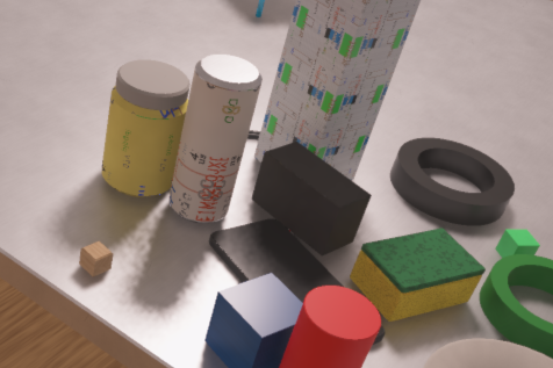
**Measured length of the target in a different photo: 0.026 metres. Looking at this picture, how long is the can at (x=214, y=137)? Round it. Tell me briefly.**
Looks like 0.14 metres.

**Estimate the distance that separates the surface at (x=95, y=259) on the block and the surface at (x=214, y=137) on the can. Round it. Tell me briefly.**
Straight line: 0.13 metres.

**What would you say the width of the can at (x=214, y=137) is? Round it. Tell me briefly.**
Approximately 0.05 metres.

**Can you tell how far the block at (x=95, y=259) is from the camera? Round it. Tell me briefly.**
Roughly 0.61 metres from the viewpoint.

